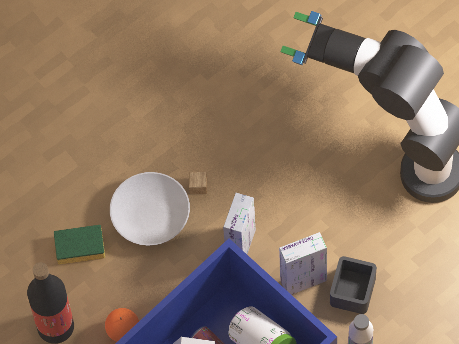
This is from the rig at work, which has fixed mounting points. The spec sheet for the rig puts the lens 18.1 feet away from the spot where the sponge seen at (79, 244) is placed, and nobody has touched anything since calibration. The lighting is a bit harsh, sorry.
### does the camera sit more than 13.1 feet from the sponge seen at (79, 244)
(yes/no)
Yes

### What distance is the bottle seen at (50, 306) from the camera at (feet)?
17.3

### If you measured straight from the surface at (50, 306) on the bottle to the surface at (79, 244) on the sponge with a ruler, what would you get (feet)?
1

